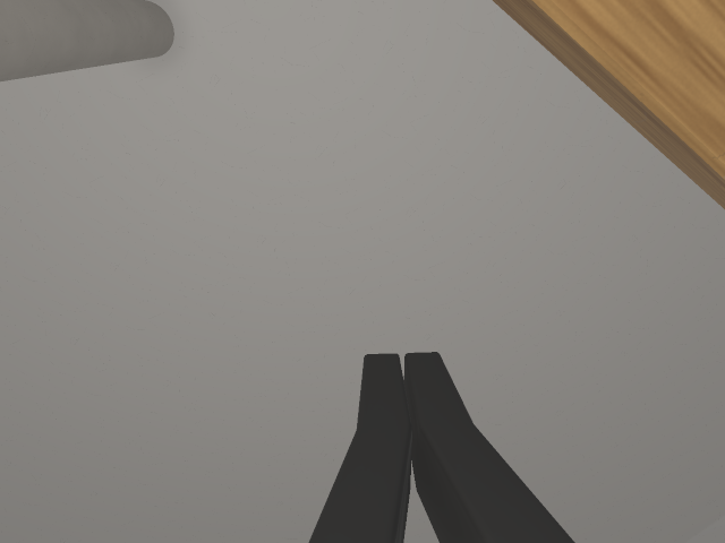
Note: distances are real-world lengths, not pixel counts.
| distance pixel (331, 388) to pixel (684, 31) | 47 inches |
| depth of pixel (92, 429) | 49 inches |
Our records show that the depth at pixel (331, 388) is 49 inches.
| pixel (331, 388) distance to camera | 49 inches |
